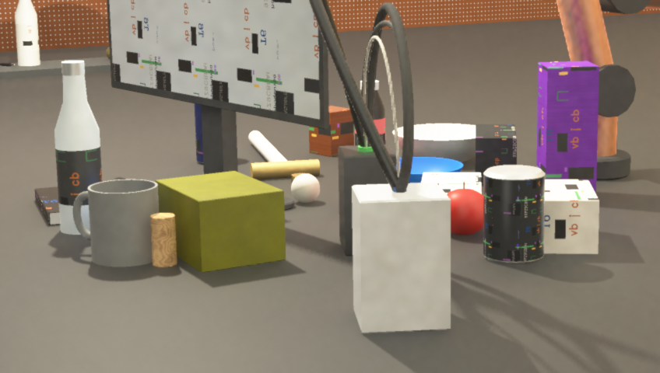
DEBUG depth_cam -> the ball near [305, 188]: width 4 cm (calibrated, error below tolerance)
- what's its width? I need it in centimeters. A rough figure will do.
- 4 cm
